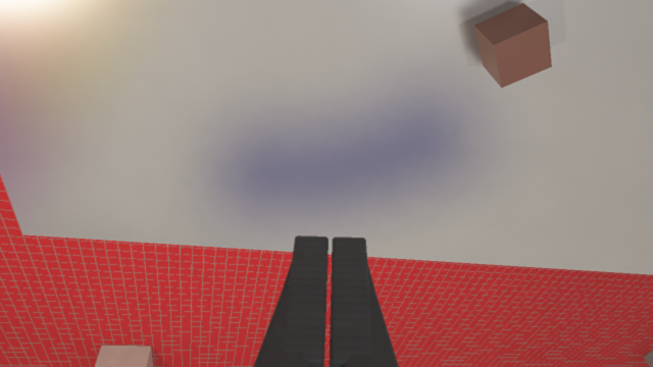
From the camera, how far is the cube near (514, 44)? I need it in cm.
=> about 24.4 centimeters
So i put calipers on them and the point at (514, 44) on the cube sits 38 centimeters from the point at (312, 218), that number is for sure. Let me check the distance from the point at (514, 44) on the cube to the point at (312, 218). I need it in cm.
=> 38 centimeters
